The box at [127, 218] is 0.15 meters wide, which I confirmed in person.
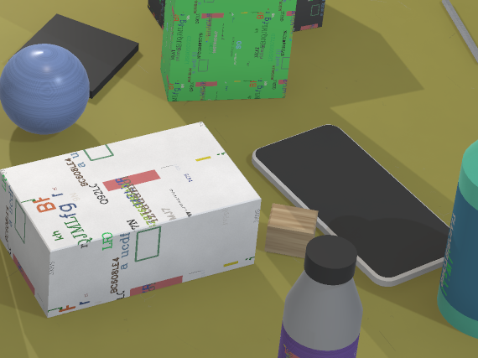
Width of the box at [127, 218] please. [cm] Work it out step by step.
True span = 15.0 cm (from the question)
No estimate is needed, so the answer is 15.0 cm.
